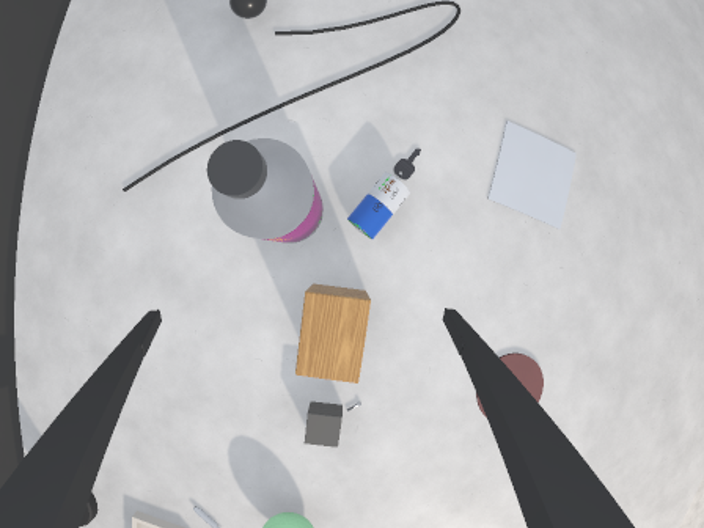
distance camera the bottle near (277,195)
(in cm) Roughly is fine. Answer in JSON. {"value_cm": 23}
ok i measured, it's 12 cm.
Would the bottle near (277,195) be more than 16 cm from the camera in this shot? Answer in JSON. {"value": false}
